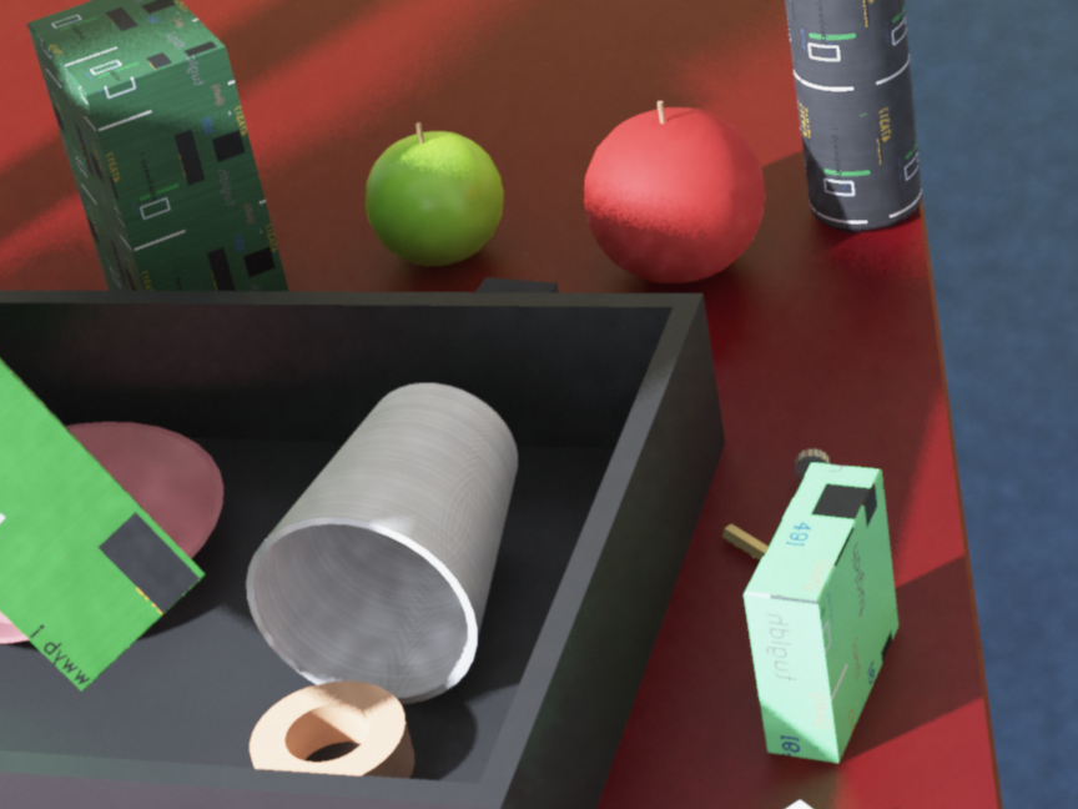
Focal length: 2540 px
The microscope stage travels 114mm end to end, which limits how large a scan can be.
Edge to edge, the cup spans 81mm.
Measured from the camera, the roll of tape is 951mm away.
